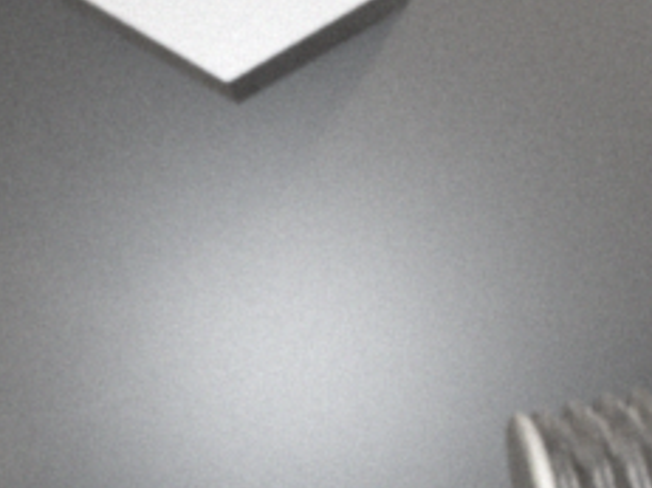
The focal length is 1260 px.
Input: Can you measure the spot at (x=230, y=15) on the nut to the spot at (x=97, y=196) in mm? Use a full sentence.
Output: The distance from the spot at (x=230, y=15) on the nut to the spot at (x=97, y=196) is 31 millimeters.
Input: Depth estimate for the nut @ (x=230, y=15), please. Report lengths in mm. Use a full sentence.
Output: The depth of the nut @ (x=230, y=15) is 125 millimeters.
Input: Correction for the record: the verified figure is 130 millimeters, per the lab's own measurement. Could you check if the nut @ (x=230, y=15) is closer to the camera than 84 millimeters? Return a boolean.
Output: False
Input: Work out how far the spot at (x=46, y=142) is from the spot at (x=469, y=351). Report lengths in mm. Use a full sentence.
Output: Taking depth into account, the spot at (x=46, y=142) and the spot at (x=469, y=351) are 56 millimeters apart.
